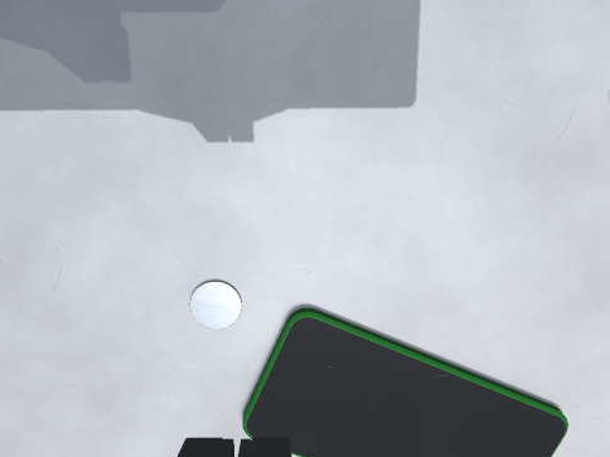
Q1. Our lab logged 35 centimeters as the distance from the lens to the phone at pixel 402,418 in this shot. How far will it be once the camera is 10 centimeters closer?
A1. 25 centimeters

